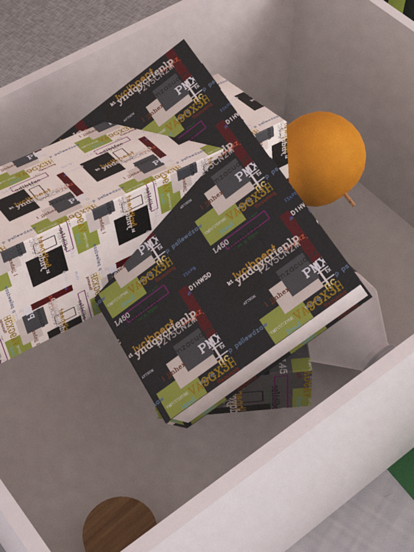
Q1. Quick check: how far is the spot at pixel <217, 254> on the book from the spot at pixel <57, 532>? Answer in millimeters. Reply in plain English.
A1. Somewhere around 217 mm.

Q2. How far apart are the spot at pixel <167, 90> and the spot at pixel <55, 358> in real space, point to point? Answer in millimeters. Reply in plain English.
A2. I get 224 mm.

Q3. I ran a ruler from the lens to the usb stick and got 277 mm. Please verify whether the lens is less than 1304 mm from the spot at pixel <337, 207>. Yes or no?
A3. yes

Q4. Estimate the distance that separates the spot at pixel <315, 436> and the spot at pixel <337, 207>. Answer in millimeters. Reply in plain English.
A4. It comes to 325 mm.

